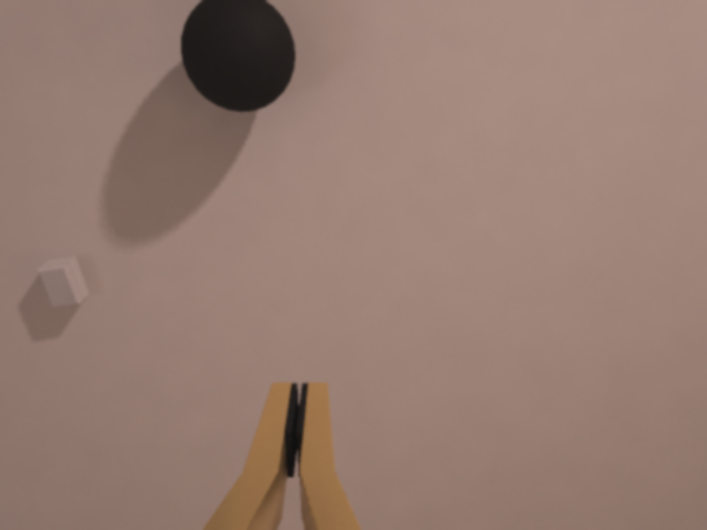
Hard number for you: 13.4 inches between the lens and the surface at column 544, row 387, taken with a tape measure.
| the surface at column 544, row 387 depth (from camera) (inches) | 13.4 |
